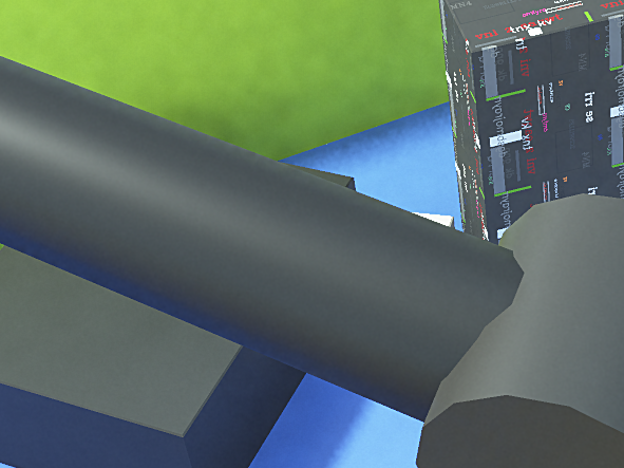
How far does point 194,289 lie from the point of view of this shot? Approximately 42 cm
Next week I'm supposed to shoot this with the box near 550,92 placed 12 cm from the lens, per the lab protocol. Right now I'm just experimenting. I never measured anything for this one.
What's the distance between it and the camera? Approximately 80.9 cm
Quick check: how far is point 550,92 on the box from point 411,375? Approximately 42.9 cm
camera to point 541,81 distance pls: Approximately 80.4 cm
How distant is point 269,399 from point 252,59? Approximately 21.5 cm
